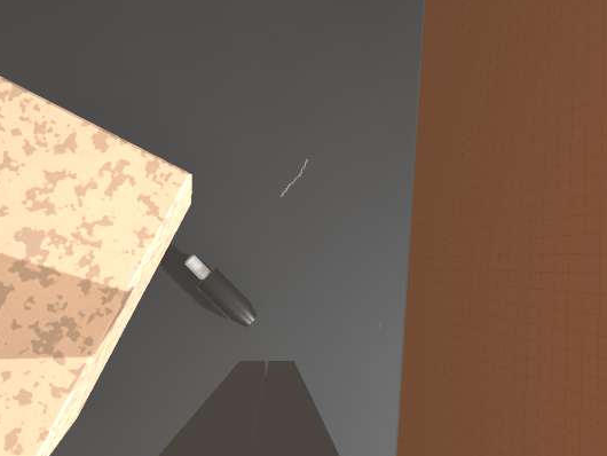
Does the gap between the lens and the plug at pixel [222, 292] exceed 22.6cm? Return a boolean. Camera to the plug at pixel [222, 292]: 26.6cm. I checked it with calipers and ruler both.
true
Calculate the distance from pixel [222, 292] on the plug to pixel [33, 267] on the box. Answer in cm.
10.9cm
